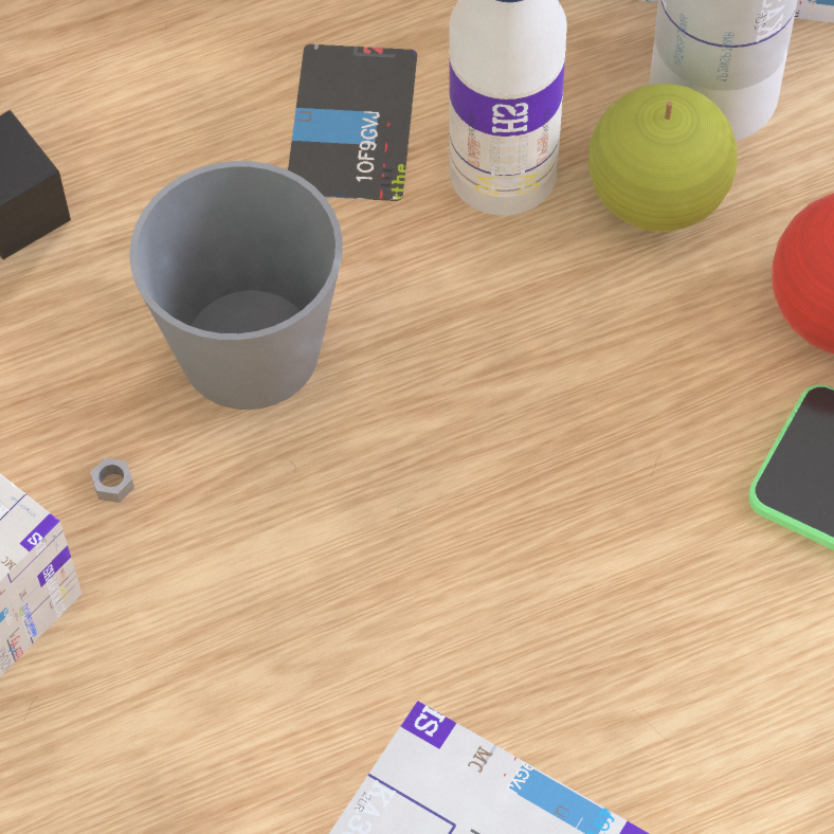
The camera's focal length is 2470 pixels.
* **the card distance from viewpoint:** 1149mm
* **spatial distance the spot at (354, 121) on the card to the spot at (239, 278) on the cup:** 106mm
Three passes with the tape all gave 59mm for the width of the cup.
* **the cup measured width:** 59mm
